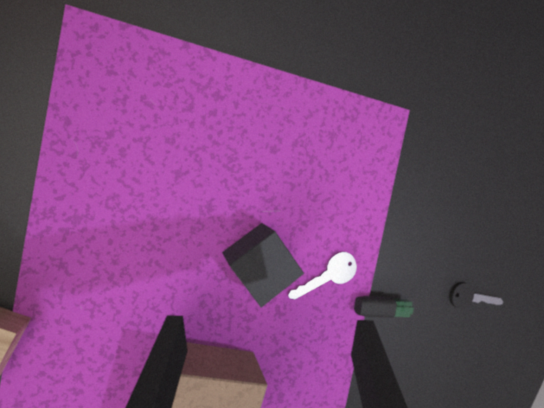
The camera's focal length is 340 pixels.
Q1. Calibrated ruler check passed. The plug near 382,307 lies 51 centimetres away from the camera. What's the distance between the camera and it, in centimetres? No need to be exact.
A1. The depth of the plug near 382,307 is 51 centimetres.

